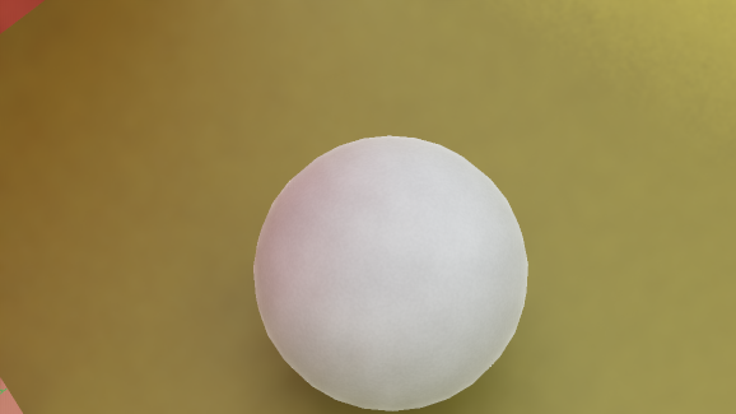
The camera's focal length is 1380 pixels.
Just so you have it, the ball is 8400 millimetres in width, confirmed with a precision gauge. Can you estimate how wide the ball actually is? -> I think there's been a mix-up: it looks like 66 millimetres, not 8400 millimetres.
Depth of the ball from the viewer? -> ~310 millimetres
